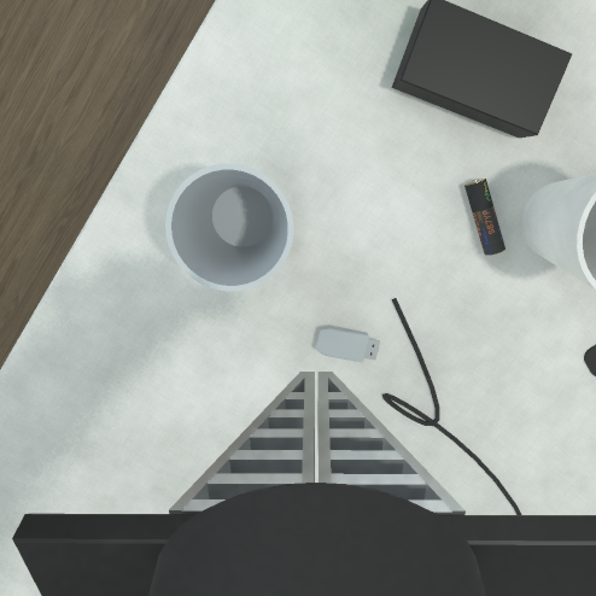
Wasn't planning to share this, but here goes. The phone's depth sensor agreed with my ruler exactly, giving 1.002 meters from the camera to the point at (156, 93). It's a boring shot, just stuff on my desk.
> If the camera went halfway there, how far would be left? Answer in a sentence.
Going by the figure you gave, it's 0.501 meters.
